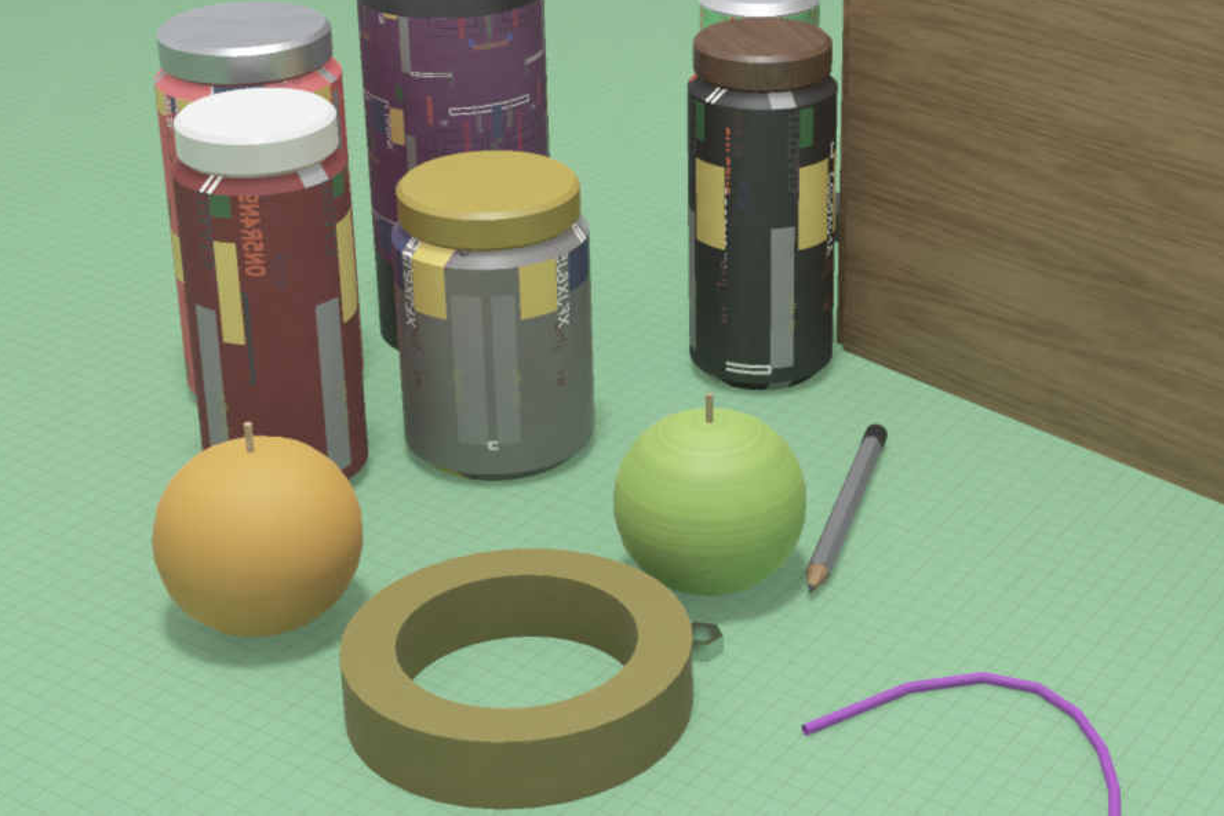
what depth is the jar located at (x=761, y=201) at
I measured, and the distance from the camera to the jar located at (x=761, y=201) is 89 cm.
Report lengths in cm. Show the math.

Depth ≈ 89.0 cm (as stated)
Answer: 89.0 cm
